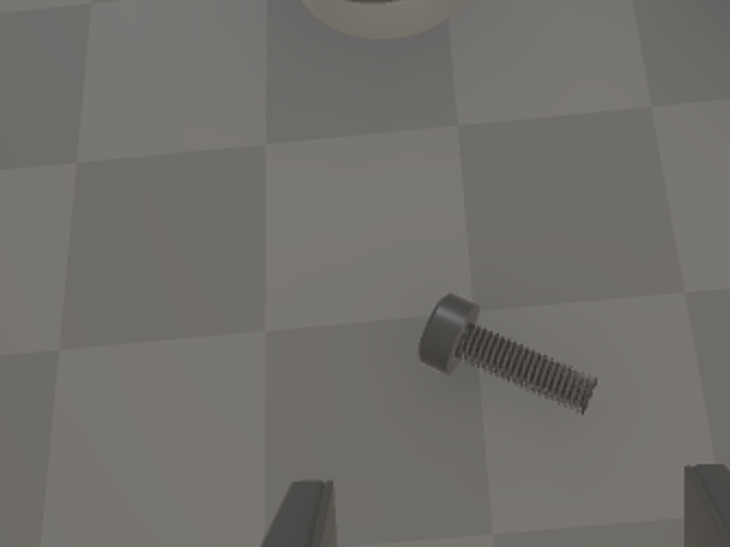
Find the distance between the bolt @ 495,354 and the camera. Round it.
20 cm.

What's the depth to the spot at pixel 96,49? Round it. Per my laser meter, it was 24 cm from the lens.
24 cm.

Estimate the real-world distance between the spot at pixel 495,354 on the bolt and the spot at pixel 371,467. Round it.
3 cm.

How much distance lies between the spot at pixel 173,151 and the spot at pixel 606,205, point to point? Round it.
9 cm.

